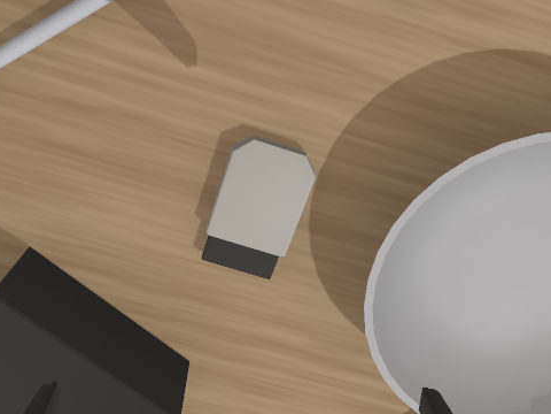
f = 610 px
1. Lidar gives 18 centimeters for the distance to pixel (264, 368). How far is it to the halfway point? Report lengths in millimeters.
90 millimeters
